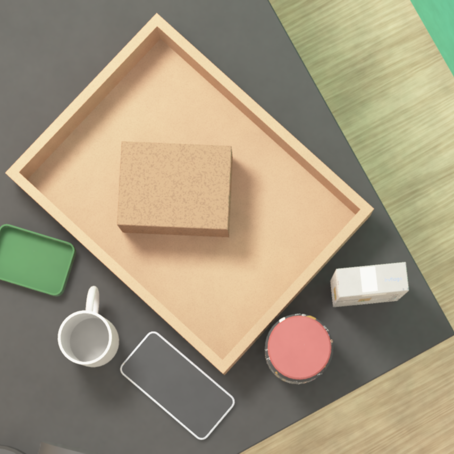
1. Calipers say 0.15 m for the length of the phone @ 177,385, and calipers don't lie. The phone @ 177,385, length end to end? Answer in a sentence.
That's given as 0.15 m.
